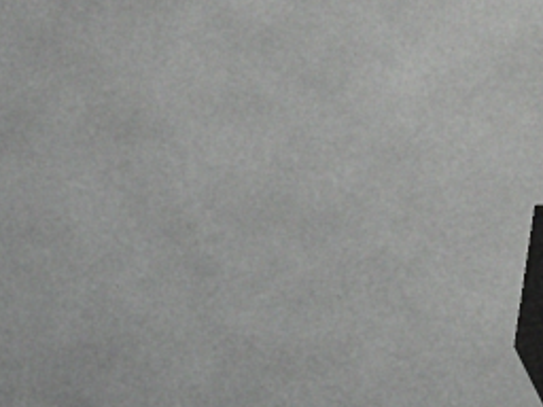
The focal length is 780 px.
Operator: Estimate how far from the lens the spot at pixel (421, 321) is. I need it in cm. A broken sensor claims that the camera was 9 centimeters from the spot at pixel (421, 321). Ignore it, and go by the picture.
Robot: 50.3 centimeters
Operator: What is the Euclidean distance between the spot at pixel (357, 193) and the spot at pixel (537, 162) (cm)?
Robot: 9.9 centimeters
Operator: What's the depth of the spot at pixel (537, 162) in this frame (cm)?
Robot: 43.7 centimeters
